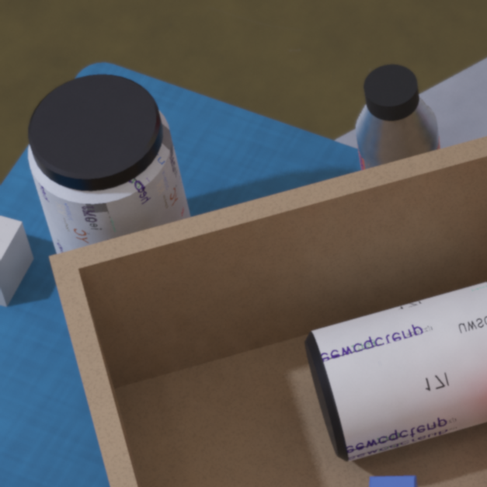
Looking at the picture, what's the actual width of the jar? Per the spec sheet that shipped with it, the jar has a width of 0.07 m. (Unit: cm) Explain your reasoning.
Real span: about 7.0 cm (your figure)
So the width is 7.0 cm.
